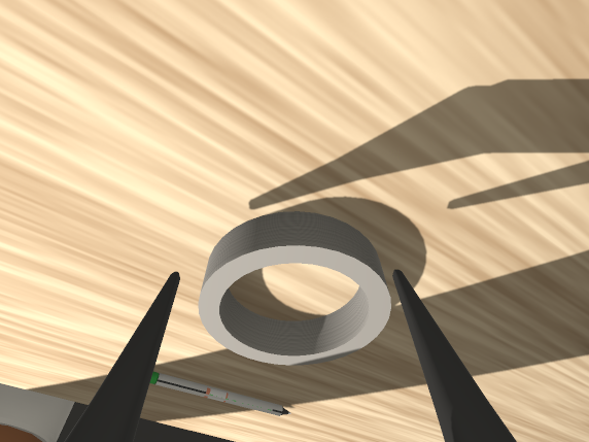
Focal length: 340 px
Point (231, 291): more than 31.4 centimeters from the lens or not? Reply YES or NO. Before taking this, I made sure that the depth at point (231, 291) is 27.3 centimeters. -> NO.
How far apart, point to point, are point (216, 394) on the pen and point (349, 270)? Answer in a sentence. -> I get 24.9 centimeters.
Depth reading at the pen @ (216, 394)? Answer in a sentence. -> It's 36.5 centimeters away.
